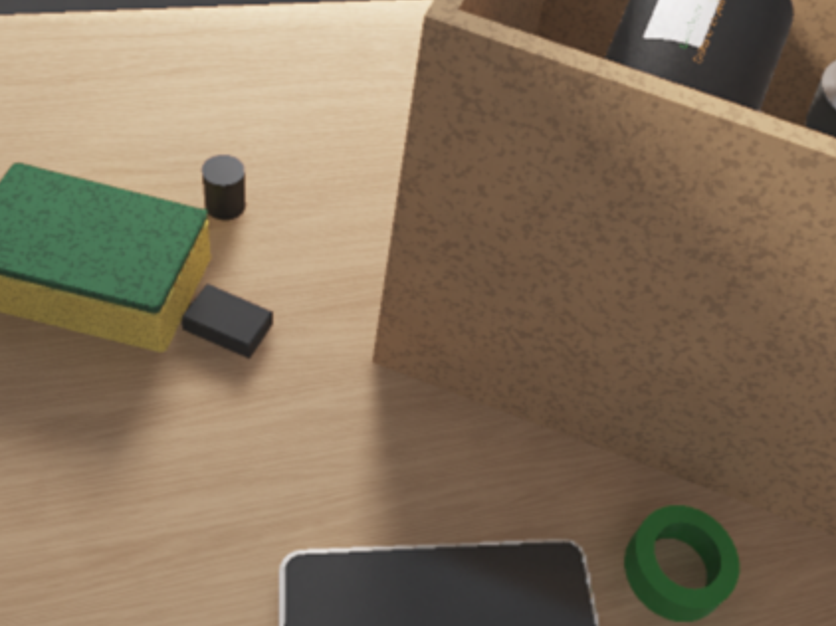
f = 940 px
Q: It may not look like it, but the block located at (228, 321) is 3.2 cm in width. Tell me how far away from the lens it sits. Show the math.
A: Physical size ≈ 3.2 cm (your figure)
Opposite edges: (217, 343), (237, 297)
Size in the image = √((237 - 217)² + (343 - 297)²) = 50 px
Depth = focal length · physical size / size in the image = 940 · 3.2 / 50 = 60.2 cm
